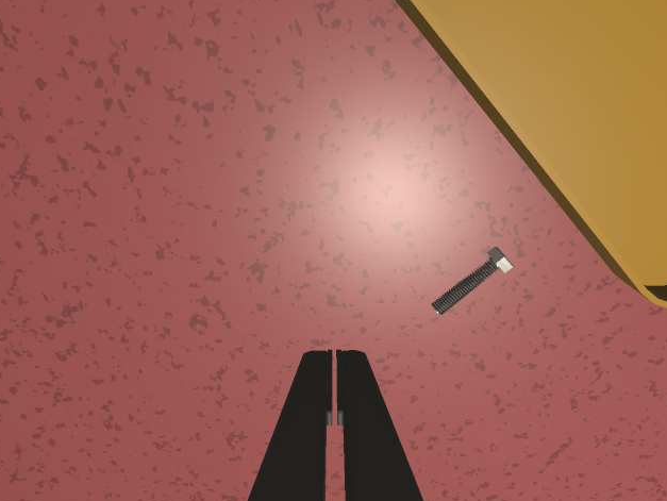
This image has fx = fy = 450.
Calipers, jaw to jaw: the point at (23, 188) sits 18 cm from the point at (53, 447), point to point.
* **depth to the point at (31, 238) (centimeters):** 24.5
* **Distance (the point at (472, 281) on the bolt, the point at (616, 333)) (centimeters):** 10.7
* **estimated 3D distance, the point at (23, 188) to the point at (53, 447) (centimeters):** 18
